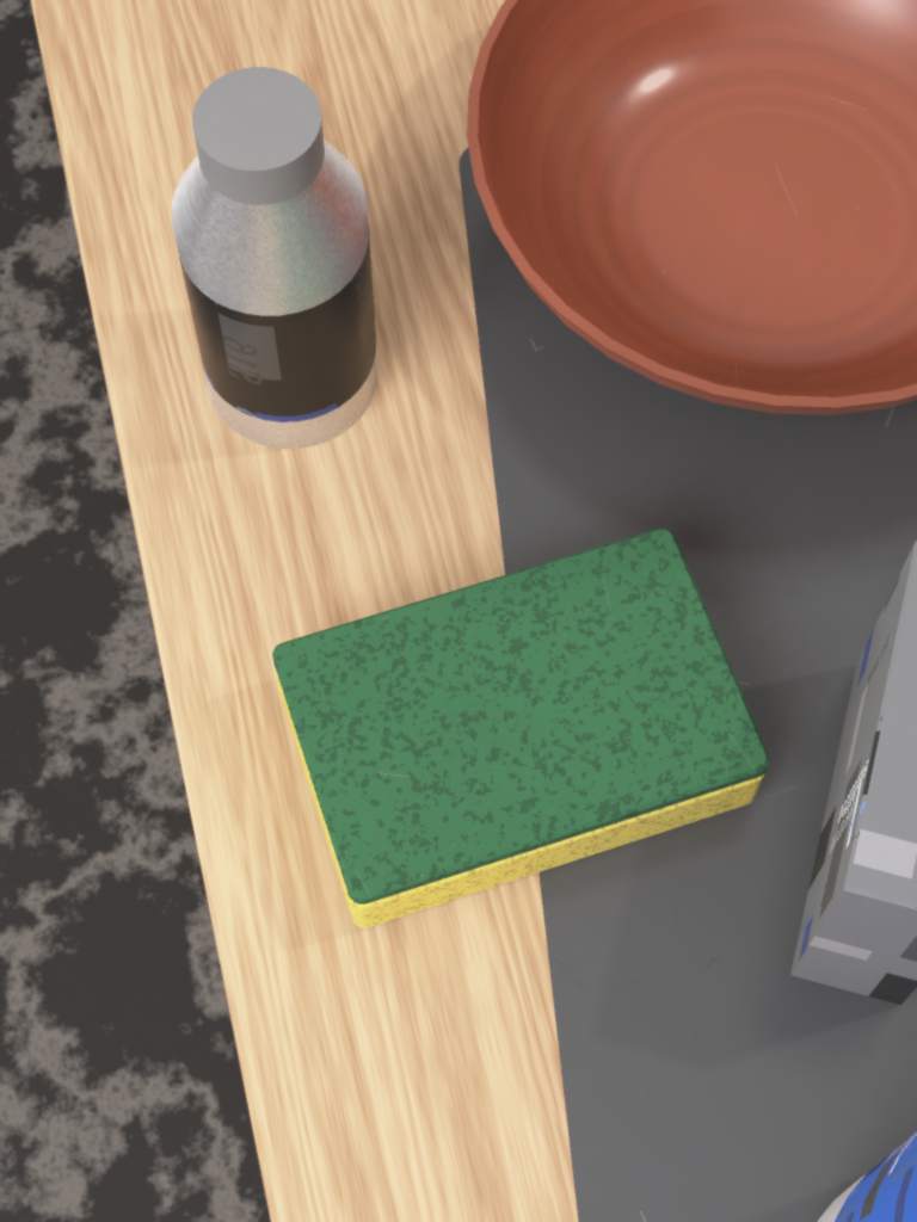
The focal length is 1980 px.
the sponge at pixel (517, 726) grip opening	74mm
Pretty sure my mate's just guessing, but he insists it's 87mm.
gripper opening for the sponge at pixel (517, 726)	74mm
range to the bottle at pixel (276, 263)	477mm
